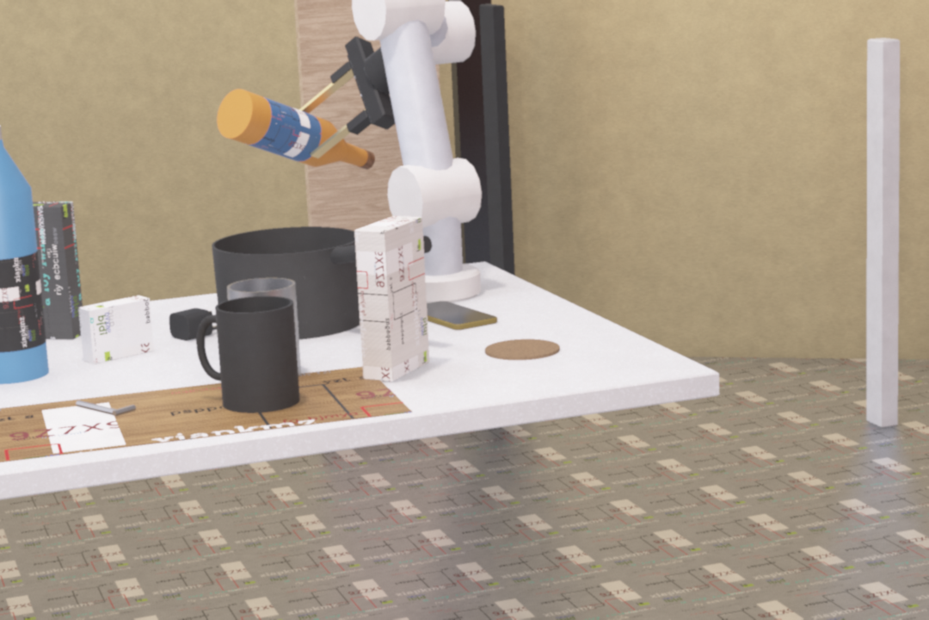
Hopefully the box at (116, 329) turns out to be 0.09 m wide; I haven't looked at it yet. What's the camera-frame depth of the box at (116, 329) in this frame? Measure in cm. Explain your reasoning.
Actual size ≈ 9.3 cm
Edge pixels: (80, 337), (150, 323)
Size in pixels = √((150 − 80)² + (337 − 323)²) = 71 px
Focal length ≈ 1850 px
Distance = focal length × actual size ÷ size in pixels = 1850 × 9.3 ÷ 71 = 242.3 cm
